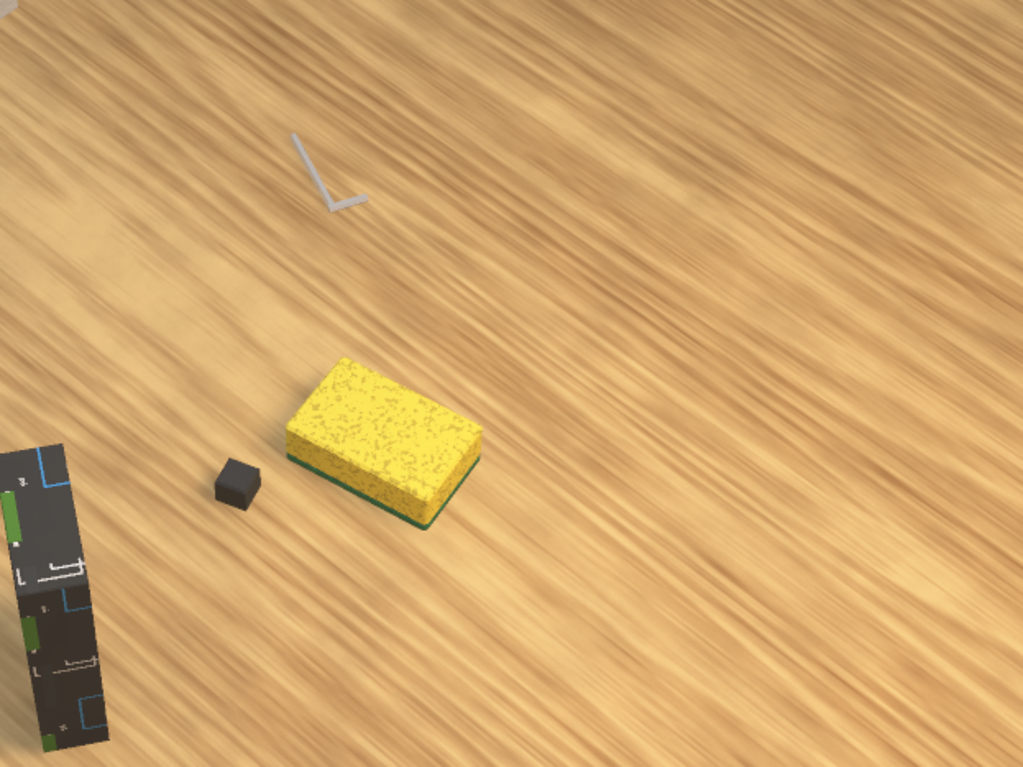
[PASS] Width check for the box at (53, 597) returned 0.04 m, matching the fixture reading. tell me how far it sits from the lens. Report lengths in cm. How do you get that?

Physical size = 4.0 cm, as given
Edges: (19, 603), (88, 592)
Size in the image = √((88 - 19)² + (603 - 592)²) = 70 px
Focal length ≈ 2480 px
Distance = focal length × physical size / size in the image = 2480 × 4.0 / 70 = 141.7 cm
